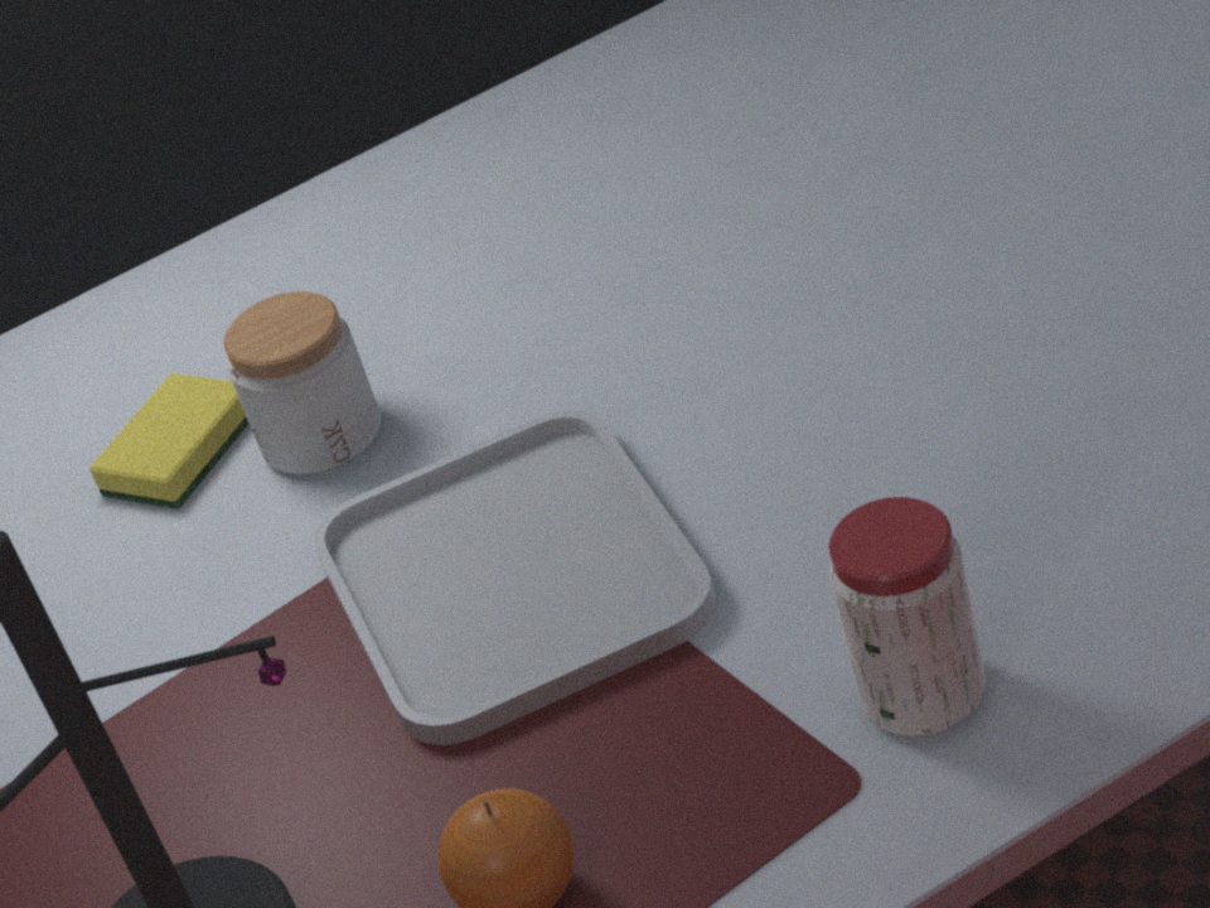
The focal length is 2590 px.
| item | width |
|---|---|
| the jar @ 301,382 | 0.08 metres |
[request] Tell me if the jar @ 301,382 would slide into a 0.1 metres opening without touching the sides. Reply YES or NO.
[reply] YES
